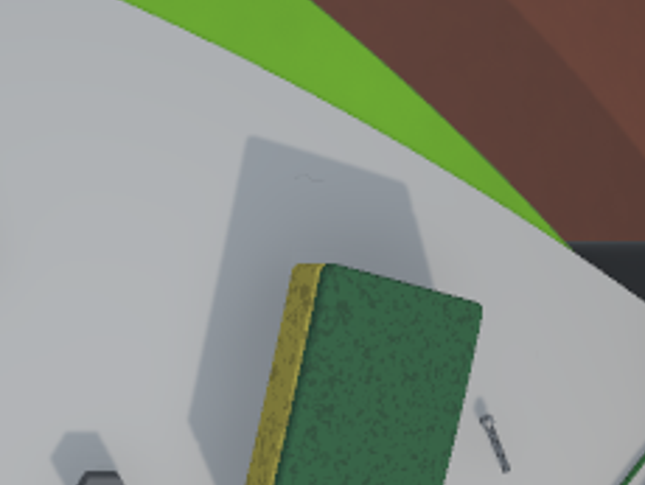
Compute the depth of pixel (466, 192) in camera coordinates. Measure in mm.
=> Approximately 312 millimetres
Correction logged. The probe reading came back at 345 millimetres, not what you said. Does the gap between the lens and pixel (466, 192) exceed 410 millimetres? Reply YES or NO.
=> NO
